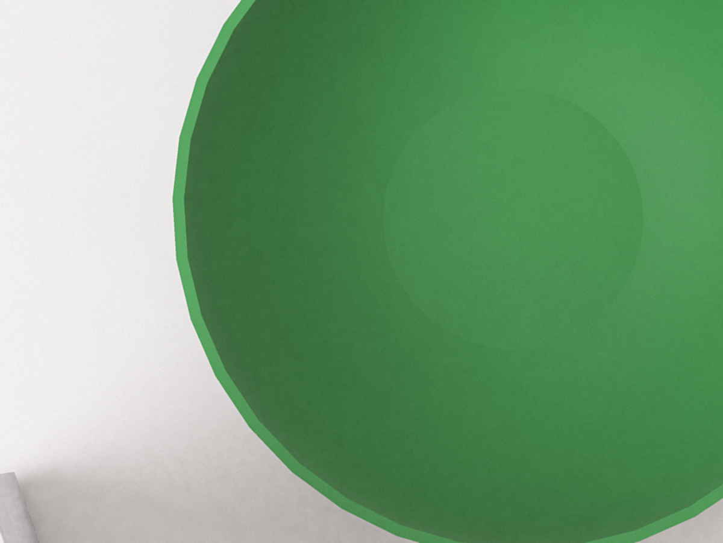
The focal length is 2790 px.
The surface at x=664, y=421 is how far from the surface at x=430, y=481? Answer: The 3D distance between the surface at x=430, y=481 and the surface at x=664, y=421 comes to 6.6 cm.
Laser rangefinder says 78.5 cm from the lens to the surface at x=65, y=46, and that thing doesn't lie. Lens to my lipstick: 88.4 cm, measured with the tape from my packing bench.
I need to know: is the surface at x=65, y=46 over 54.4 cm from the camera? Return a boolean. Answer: true
